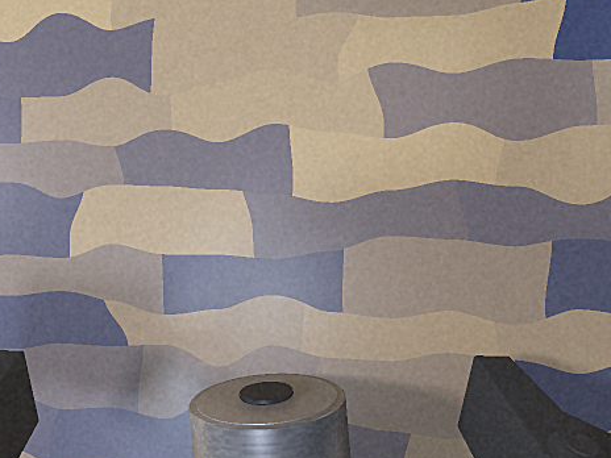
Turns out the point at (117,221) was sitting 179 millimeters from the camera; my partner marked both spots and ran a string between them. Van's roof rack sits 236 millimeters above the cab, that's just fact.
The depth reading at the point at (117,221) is 179 millimeters.
